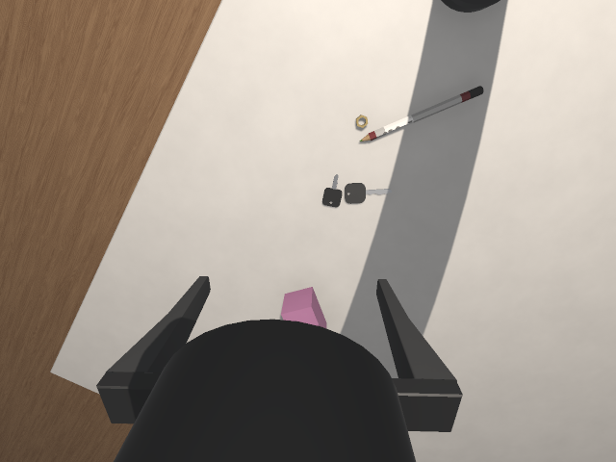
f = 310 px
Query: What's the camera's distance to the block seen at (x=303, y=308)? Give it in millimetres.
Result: 433 millimeters
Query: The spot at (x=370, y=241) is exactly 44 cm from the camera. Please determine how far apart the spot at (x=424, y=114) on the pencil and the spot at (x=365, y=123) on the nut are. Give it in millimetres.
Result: 68 millimeters
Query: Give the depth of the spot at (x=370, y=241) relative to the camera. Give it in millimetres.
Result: 440 millimeters
